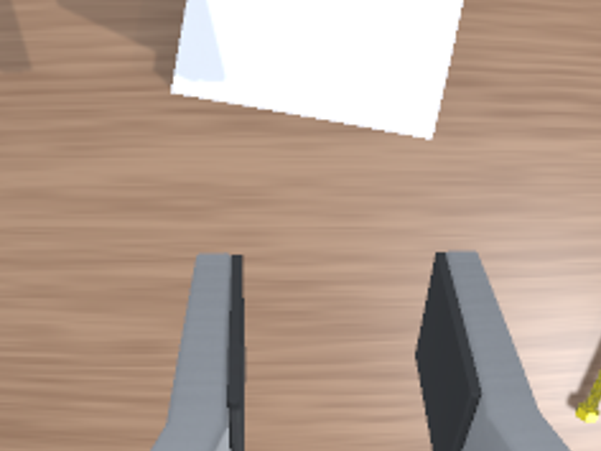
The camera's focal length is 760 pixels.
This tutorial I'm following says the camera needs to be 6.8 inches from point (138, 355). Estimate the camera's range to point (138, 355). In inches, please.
7.1
